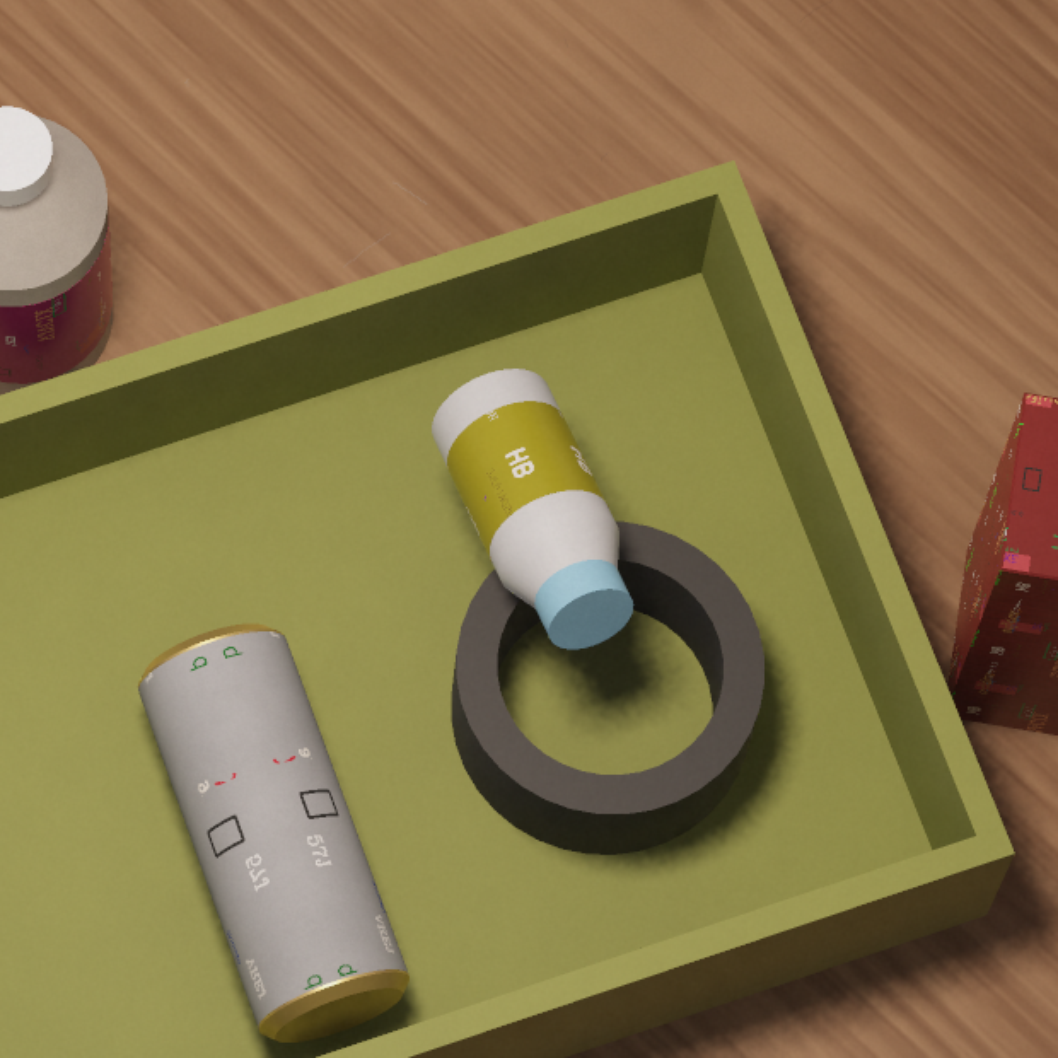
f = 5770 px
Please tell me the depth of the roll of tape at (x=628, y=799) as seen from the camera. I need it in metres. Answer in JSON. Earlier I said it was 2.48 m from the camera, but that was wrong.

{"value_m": 1.92}

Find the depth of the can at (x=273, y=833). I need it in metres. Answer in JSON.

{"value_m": 1.91}

